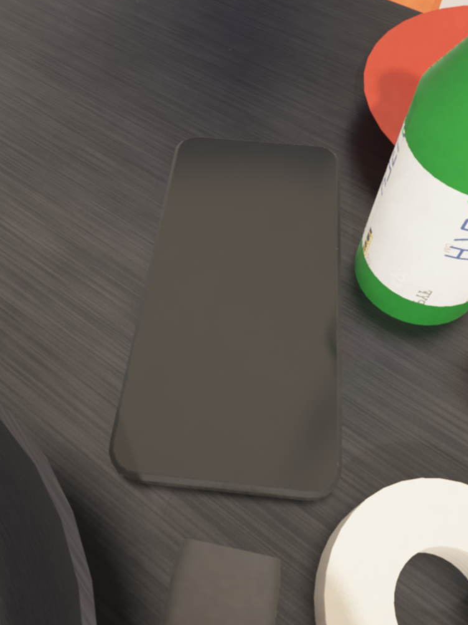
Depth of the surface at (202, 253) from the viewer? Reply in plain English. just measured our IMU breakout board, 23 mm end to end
In camera coordinates, the surface at (202, 253) has a depth of 209 mm.
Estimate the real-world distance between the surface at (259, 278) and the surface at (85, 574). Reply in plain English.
The 3D distance between the surface at (259, 278) and the surface at (85, 574) comes to 122 mm.
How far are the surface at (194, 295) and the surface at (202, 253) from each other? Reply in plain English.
As the crow flies, the surface at (194, 295) to the surface at (202, 253) is 20 mm.
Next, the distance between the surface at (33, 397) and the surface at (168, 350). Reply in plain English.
Taking depth into account, the surface at (33, 397) and the surface at (168, 350) are 52 mm apart.
